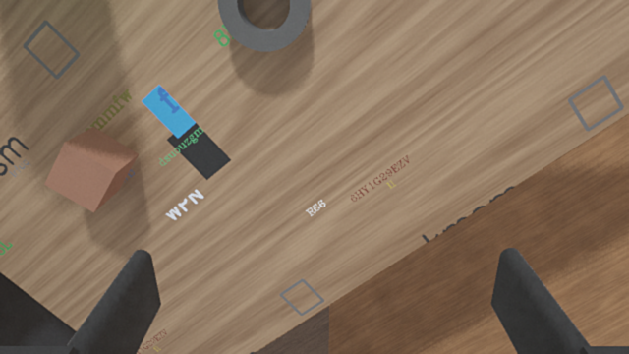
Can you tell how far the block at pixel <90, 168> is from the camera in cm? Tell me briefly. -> Around 28 cm.
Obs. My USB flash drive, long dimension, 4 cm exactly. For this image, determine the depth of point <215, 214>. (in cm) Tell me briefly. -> It's 33 cm away.
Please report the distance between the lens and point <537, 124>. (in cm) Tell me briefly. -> Looks like 30 cm.
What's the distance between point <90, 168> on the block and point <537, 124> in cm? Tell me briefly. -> They're about 30 cm apart.
